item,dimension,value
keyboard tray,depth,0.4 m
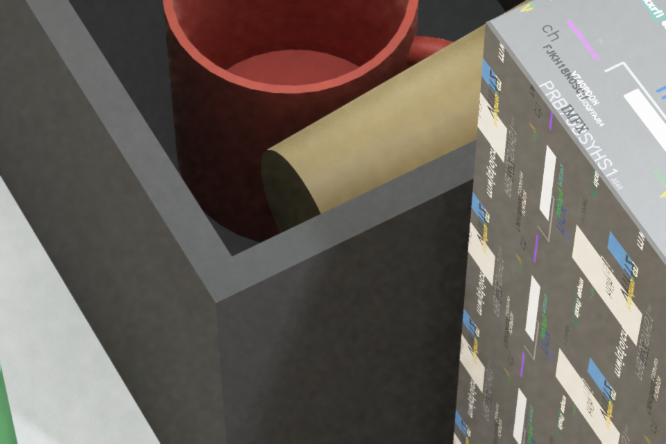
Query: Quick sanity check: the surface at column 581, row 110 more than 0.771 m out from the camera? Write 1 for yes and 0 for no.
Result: 0
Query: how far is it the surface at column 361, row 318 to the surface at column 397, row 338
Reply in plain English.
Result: The segment joining the surface at column 361, row 318 and the surface at column 397, row 338 has a length of 0.026 m.
